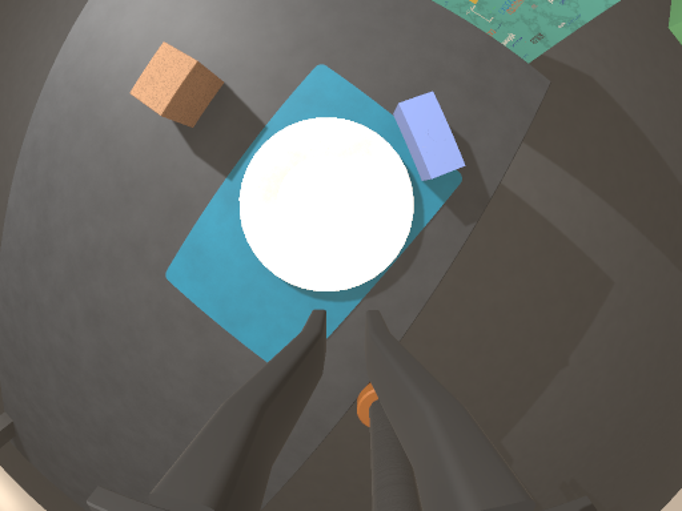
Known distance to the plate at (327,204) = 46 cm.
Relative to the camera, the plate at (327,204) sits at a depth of 46 cm.
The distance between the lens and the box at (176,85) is 35 cm.
